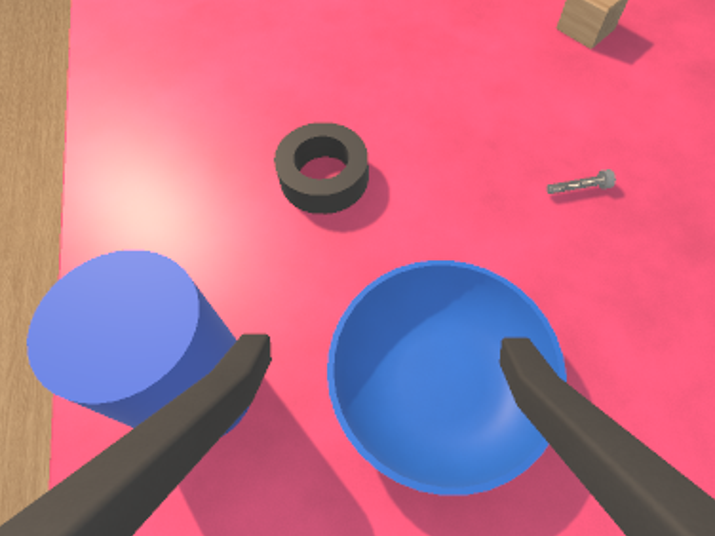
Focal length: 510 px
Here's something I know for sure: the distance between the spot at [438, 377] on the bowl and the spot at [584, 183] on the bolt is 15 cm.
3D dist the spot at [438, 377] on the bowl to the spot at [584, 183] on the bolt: 15 cm
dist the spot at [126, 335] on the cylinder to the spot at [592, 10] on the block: 35 cm
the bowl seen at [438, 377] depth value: 25 cm
